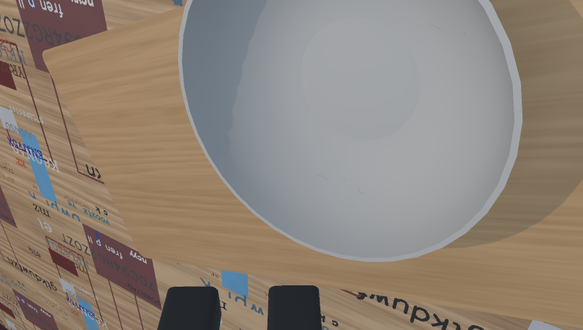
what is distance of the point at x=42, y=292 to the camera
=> 75.6 cm
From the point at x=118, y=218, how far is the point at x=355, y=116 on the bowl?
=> 33.9 cm
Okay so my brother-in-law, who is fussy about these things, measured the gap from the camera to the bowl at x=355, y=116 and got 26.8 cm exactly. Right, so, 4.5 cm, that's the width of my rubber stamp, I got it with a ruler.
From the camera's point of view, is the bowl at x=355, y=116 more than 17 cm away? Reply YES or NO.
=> YES
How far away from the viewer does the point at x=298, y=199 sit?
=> 28.7 cm
